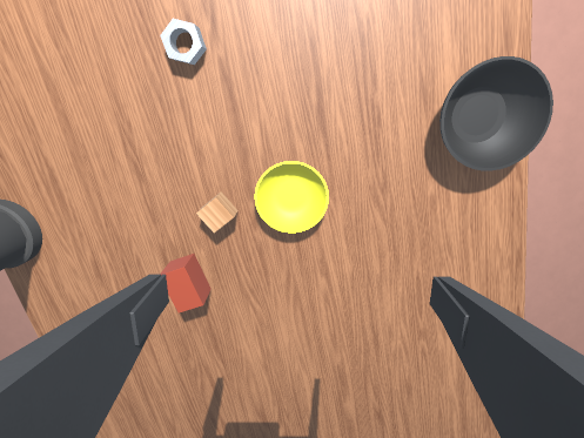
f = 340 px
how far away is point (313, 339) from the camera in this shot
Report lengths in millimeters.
Relative to the camera, point (313, 339) sits at a depth of 500 mm.

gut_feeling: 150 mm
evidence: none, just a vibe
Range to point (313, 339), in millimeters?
Measured from the camera, point (313, 339) is 500 mm away.

